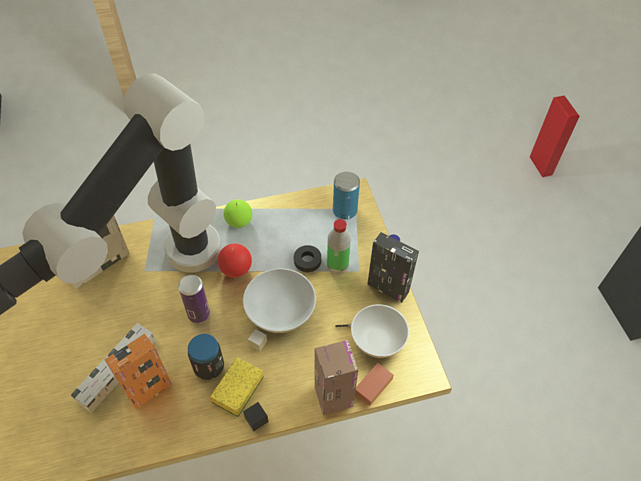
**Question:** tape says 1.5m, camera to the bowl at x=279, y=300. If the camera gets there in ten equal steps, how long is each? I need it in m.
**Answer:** 0.15m

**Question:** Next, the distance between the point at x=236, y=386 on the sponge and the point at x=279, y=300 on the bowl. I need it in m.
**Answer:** Approx. 0.248m

